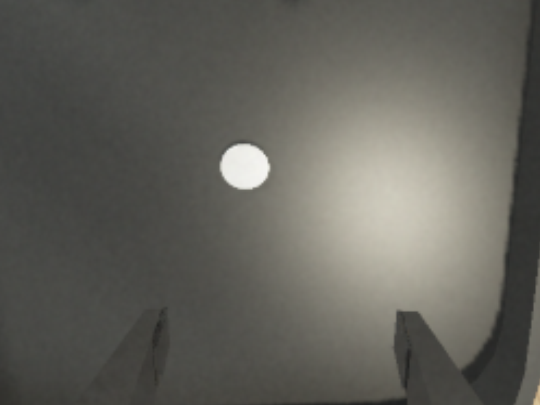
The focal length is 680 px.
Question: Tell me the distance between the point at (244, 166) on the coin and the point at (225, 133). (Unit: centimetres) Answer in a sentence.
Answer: Measured point to point, the point at (244, 166) on the coin and the point at (225, 133) are 1.6 cm apart.

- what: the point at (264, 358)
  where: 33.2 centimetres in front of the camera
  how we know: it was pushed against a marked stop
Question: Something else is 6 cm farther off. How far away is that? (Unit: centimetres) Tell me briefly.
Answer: That comes to 39.2 cm.

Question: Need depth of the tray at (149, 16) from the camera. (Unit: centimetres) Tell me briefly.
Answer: The tray at (149, 16) is at a depth of 25.8 cm.

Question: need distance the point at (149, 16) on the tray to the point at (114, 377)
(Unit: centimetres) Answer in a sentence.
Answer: From the point at (149, 16) on the tray to the point at (114, 377) it is 15.2 cm.

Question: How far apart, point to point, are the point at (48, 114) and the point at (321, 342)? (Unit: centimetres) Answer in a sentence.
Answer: From the point at (48, 114) to the point at (321, 342) it is 16.2 cm.

